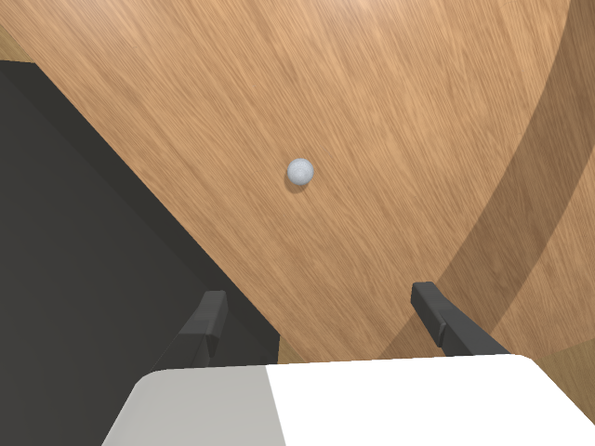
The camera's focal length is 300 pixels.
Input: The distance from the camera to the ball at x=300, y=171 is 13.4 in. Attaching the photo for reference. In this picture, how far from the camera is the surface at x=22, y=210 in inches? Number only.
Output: 18.4
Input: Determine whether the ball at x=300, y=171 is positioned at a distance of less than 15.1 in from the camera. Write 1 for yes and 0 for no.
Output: 1
